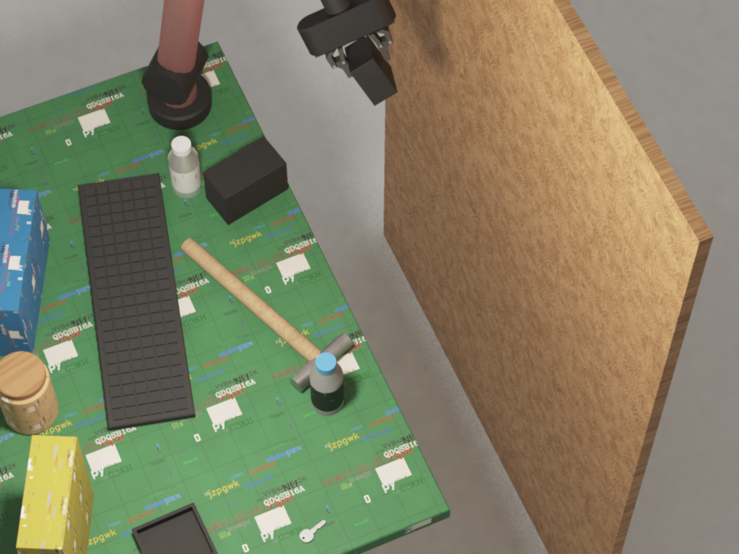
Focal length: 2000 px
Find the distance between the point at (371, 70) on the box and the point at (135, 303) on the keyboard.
52 centimetres
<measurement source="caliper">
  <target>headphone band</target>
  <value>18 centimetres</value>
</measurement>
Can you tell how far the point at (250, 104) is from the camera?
430 centimetres
